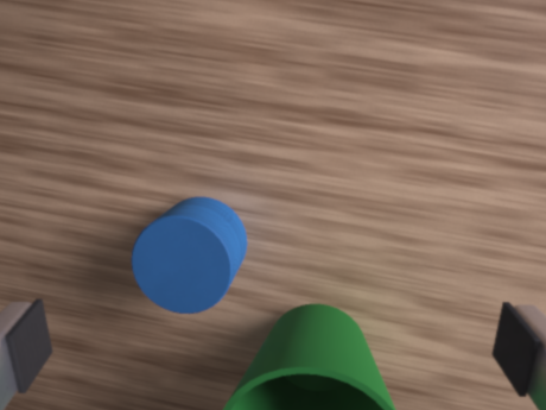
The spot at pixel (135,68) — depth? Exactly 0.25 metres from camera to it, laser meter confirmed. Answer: 0.25 metres
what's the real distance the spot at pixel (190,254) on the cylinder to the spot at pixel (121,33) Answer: 0.122 metres
